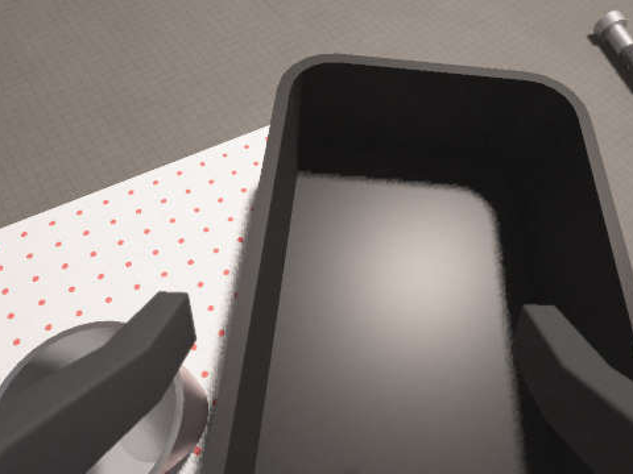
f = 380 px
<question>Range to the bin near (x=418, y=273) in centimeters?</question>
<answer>Approx. 26.5 cm.</answer>
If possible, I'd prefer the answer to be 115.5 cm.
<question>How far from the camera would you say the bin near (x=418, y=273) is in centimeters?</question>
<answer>Approx. 26.5 cm.</answer>
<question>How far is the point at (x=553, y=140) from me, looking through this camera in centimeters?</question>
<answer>Approx. 24.1 cm.</answer>
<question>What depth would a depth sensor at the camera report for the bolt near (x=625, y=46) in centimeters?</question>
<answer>Approx. 34.6 cm.</answer>
